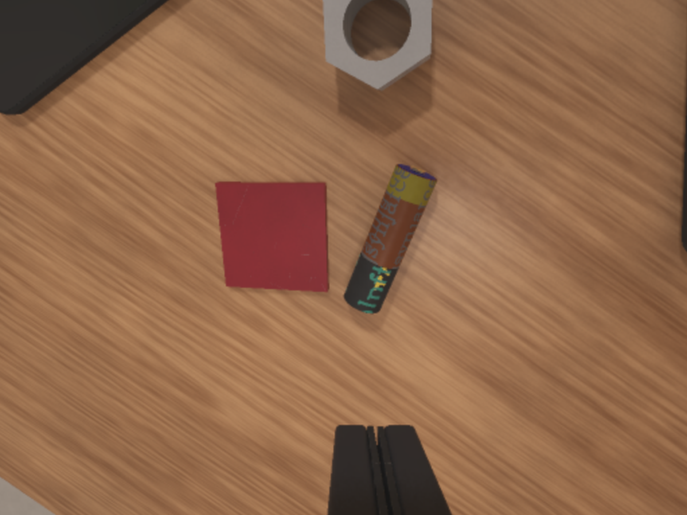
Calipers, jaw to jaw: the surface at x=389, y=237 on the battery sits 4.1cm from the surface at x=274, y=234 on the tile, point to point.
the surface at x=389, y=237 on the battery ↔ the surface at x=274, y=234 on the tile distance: 4.1cm
